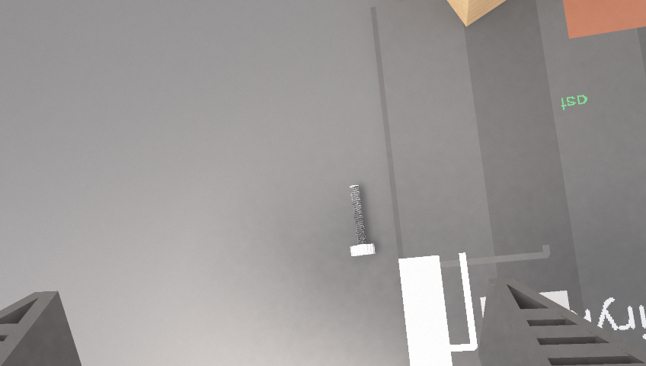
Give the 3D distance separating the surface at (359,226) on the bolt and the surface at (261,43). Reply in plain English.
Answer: Close to 70 millimetres.
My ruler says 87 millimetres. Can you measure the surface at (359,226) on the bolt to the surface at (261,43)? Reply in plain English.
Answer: Straight line: 87 millimetres.
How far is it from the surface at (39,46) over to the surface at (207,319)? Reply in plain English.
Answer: It comes to 146 millimetres.
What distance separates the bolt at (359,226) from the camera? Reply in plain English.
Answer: It's 215 millimetres away.
